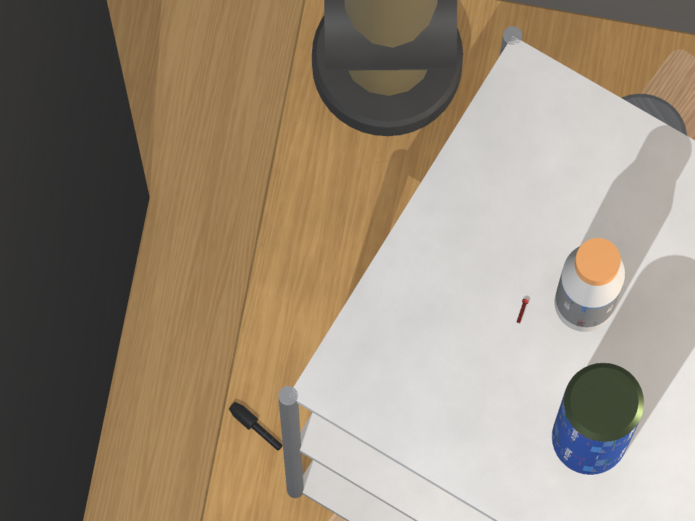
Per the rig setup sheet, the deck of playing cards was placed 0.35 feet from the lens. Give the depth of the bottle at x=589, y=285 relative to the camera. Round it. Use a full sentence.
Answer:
Measured from the camera, the bottle at x=589, y=285 is 7 feet away.
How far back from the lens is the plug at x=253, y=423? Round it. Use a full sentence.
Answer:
The plug at x=253, y=423 sits 9 feet from the camera.
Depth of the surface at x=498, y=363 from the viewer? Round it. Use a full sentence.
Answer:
Along the camera's viewing axis, the surface at x=498, y=363 is 8 feet out.
